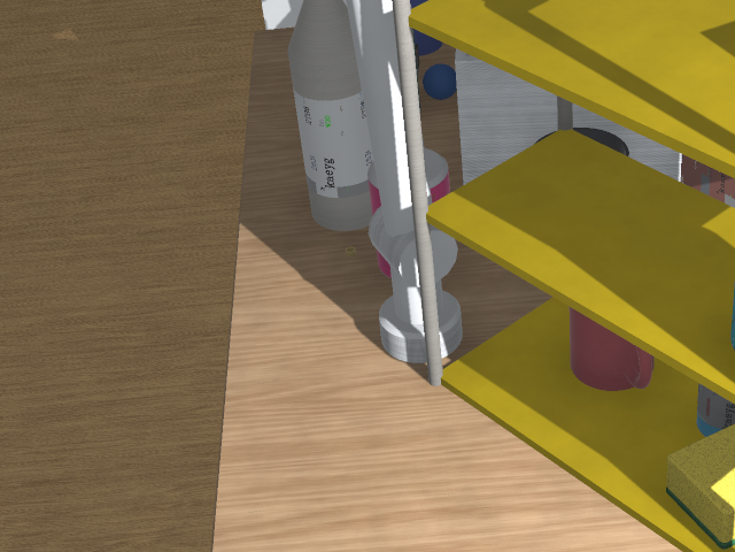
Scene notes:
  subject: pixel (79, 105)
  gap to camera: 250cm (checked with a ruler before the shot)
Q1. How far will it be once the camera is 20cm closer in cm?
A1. 230

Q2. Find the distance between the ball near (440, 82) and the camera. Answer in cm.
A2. 120.9

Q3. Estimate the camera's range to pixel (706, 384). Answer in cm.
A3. 72.9

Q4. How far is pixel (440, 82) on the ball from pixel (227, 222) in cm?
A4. 100.8

